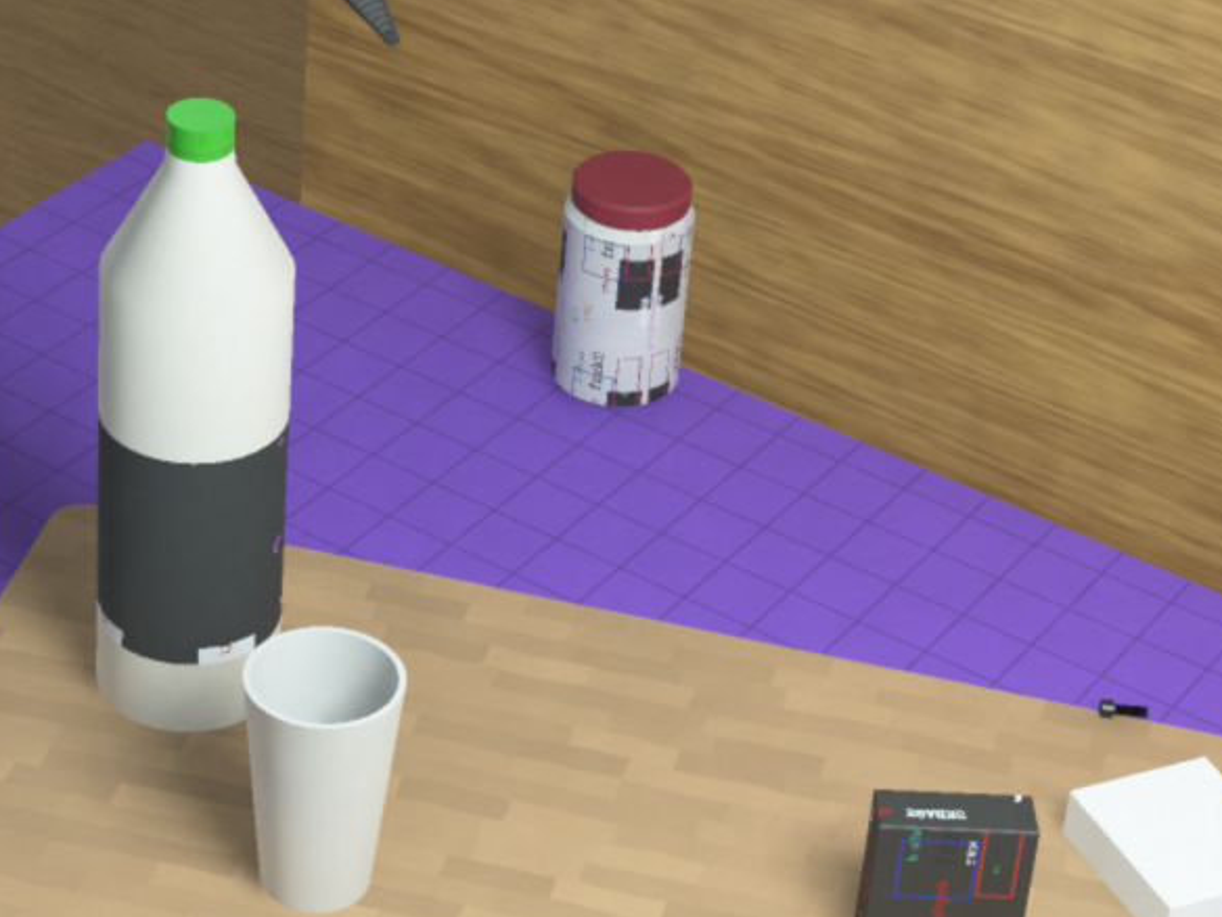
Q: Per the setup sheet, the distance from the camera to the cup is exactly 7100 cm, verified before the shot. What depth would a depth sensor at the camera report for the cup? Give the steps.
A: 7100 cm can't be right, so I'll go by the picture.
Real size ≈ 12.7 cm
Opposite edges: (324, 627), (324, 911)
Apparent size = 911 − 627 = 284 px
Focal length ≈ 3690 px
Distance = focal length × real size / apparent size = 3690 × 12.7 / 284 = 165.0 cm
